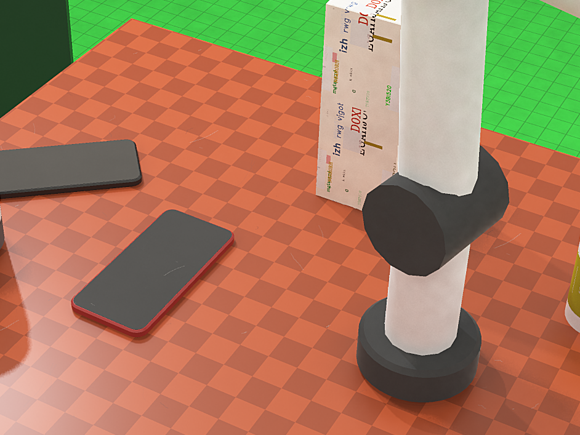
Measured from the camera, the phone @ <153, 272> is 1.111 m away.
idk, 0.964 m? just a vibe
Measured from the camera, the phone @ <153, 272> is 1.111 m away.
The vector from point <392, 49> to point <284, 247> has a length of 0.202 m.
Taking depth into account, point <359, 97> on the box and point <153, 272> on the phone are 0.234 m apart.
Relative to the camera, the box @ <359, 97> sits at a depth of 1.129 m.
